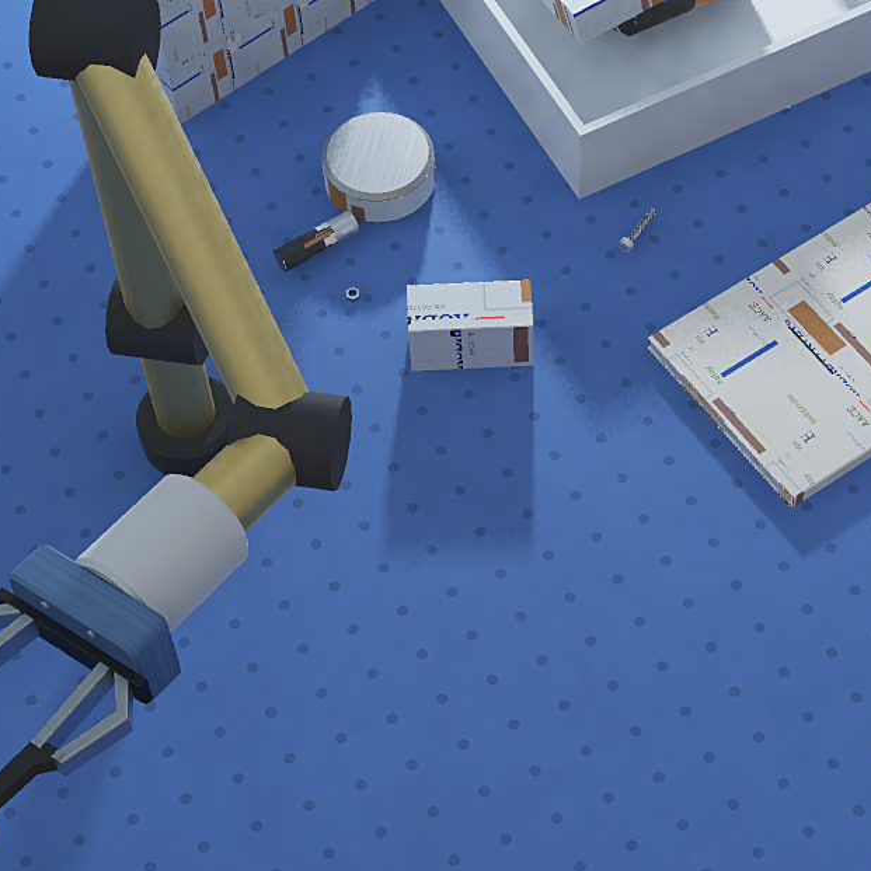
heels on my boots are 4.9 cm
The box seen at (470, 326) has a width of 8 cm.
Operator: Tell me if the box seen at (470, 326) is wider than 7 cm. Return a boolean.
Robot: True
